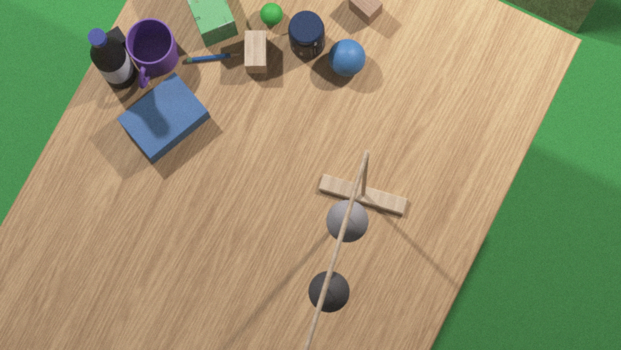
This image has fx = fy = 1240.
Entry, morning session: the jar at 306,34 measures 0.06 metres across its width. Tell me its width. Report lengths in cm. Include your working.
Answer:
Physical span = 6.0 cm, as given
No estimate is needed, so the answer is 6.0 cm.
